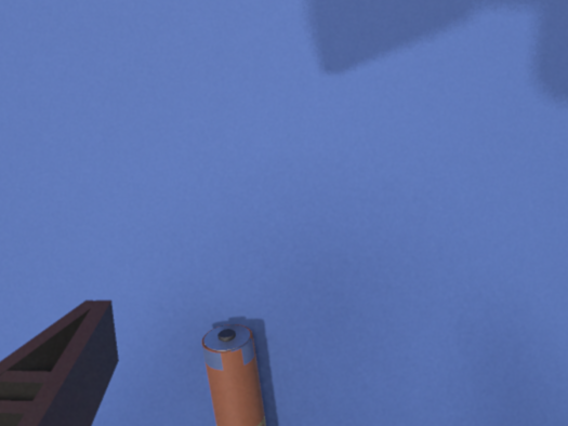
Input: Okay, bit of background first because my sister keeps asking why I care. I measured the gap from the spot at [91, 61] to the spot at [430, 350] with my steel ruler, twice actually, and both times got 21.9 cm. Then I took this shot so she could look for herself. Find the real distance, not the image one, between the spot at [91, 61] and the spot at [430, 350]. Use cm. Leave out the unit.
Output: 21.9
